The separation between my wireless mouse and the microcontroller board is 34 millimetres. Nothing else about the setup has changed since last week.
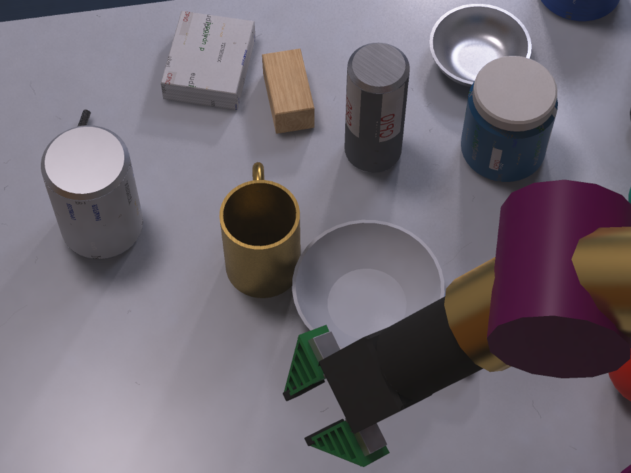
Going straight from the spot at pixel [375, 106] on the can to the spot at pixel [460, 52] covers 195 millimetres.
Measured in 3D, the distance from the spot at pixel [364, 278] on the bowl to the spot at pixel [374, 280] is 9 millimetres.
